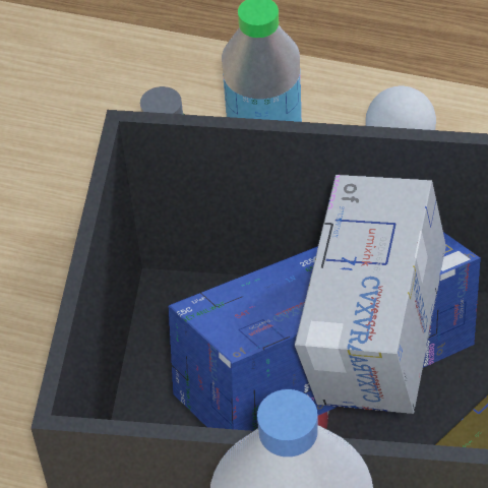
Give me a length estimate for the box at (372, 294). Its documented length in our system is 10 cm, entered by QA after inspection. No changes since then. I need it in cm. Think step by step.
True size = 10.0 cm (given)
So the length is 10.0 cm.
